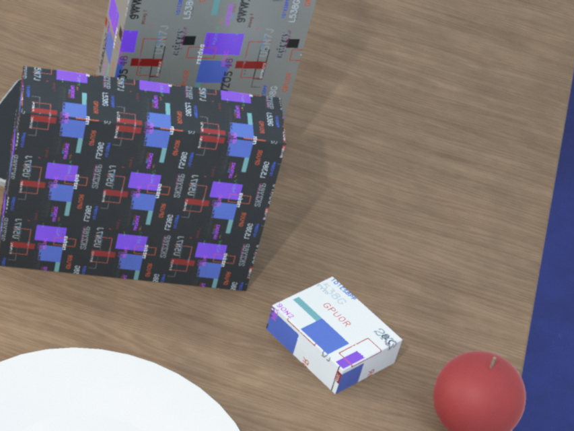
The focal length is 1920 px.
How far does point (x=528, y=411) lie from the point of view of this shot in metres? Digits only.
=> 2.6
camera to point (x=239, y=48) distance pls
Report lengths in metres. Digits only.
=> 1.61
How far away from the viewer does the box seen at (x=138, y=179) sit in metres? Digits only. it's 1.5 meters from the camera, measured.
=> 1.5
